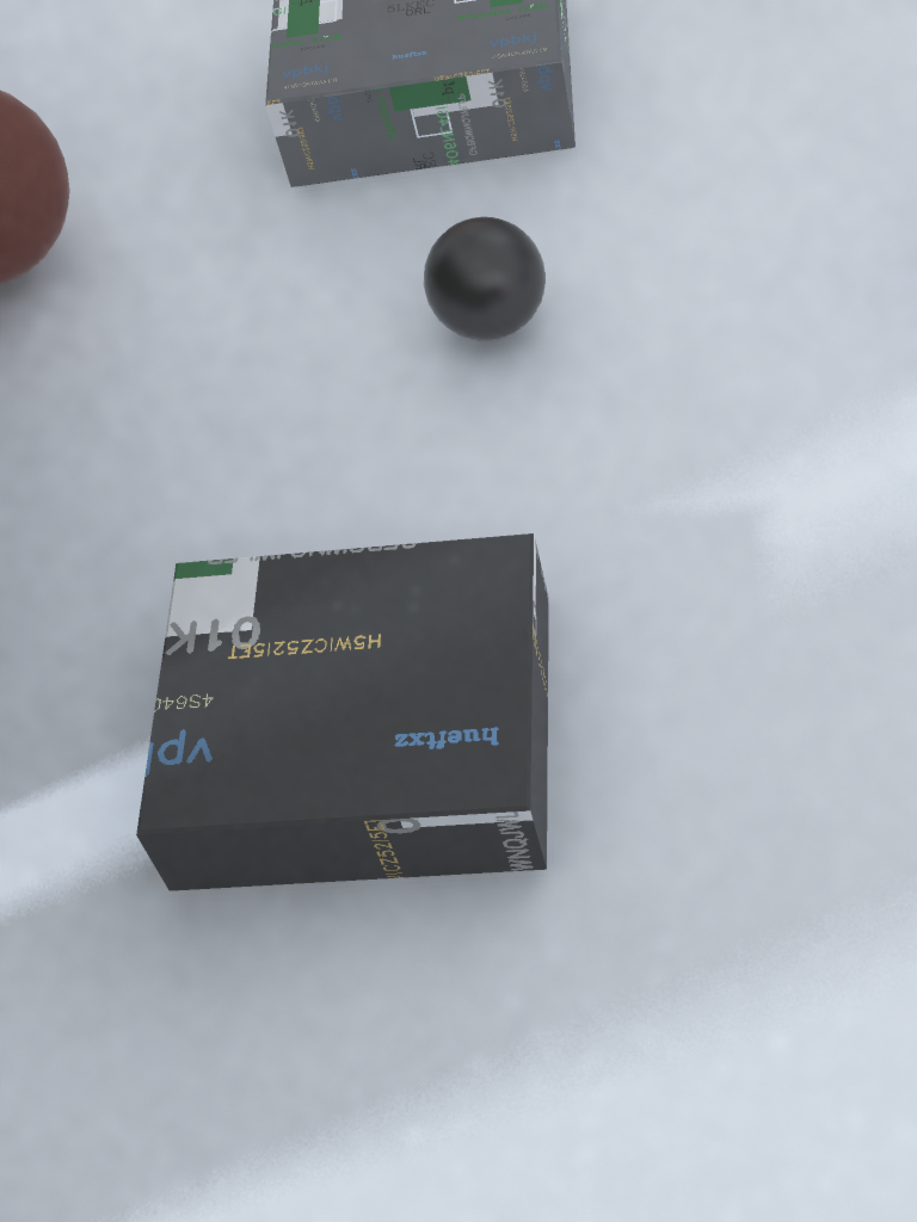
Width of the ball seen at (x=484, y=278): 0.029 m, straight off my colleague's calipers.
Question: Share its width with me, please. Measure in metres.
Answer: 0.029 m

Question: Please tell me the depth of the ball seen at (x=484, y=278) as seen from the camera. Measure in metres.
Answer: About 0.479 m

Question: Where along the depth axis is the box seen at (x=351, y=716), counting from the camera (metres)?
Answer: About 0.41 m

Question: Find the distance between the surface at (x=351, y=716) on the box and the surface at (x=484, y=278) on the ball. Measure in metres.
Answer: About 0.124 m

